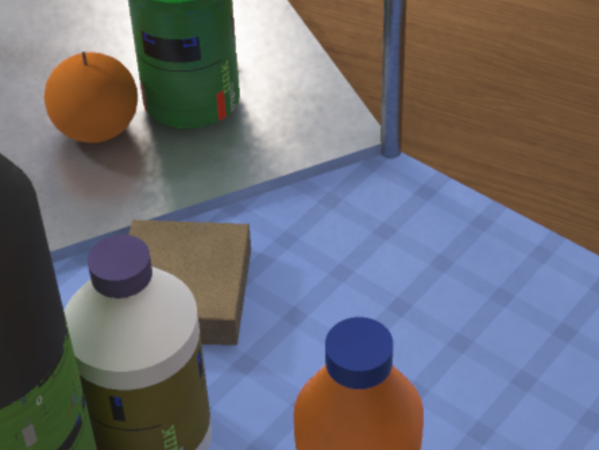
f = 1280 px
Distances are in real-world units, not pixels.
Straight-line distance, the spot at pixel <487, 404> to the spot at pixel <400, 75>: 22.7 centimetres.
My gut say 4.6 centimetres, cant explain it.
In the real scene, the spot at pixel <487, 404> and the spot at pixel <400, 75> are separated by 22.7 centimetres, point to point.
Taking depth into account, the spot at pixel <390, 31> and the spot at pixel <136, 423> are 29.9 centimetres apart.
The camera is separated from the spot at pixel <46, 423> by 58.9 centimetres.
